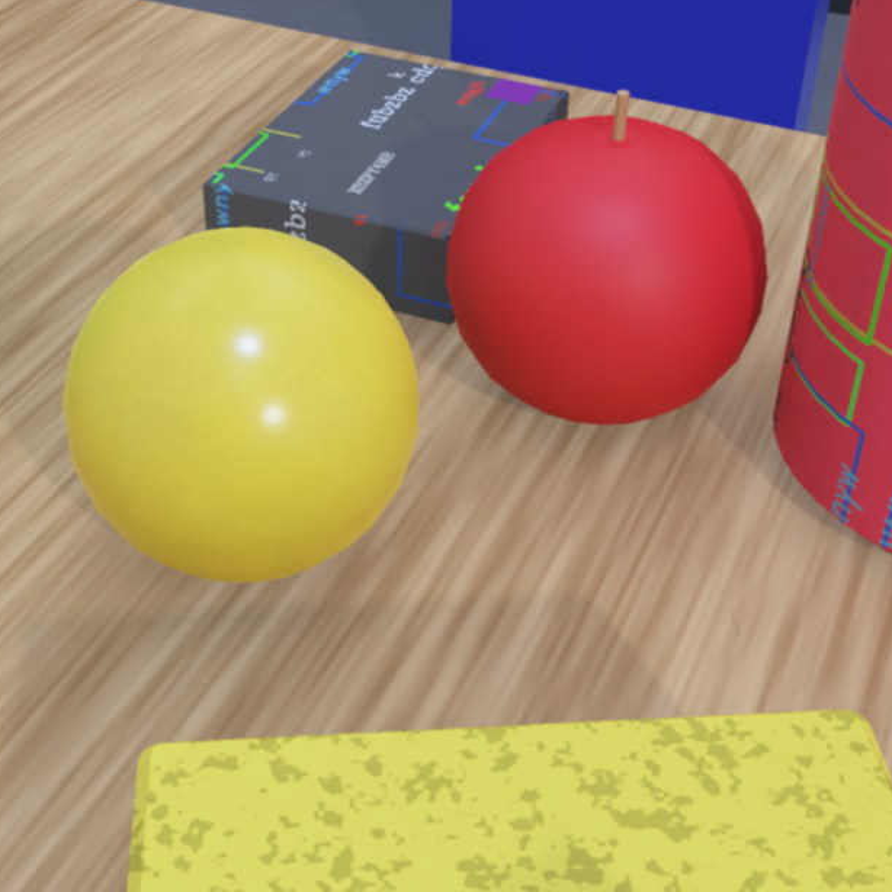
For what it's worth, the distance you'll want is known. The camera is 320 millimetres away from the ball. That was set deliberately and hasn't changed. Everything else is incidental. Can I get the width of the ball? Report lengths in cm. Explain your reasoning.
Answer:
Distance from the camera ≈ 32.0 cm (given)
Edge pixels: (83, 484), (400, 325)
Span in the image = √((400 - 83)² + (484 - 325)²) = 355 px
Focal length ≈ 1520 px
True span = distance from the camera × span in the image / focal length = 32.0 × 355 / 1520 = 7.5 cm
